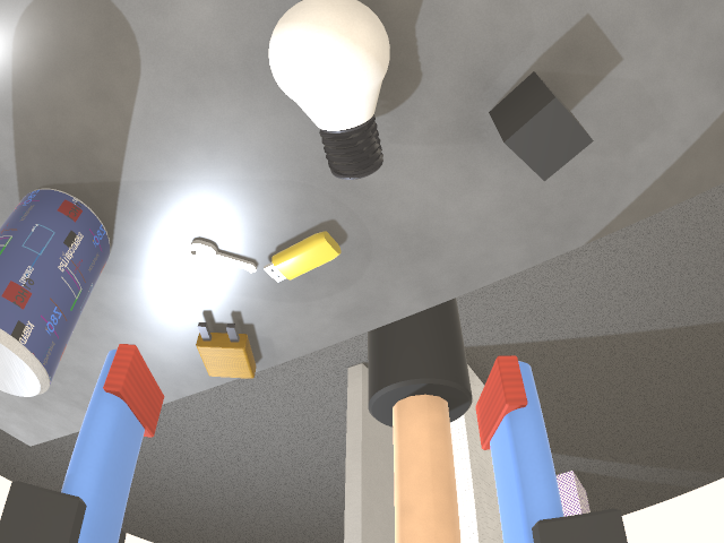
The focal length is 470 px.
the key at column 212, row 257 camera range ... 28.3 cm
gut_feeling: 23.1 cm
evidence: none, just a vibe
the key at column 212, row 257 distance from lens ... 28.3 cm
